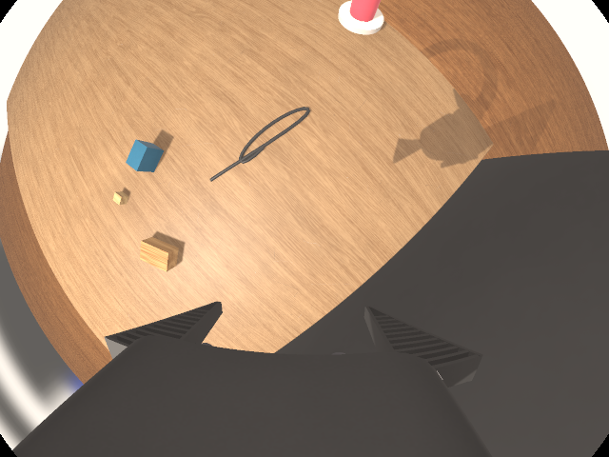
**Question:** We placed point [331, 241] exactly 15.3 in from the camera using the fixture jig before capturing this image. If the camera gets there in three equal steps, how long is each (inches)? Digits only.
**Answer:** 5.1

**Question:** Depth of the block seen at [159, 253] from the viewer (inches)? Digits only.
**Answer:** 14.3

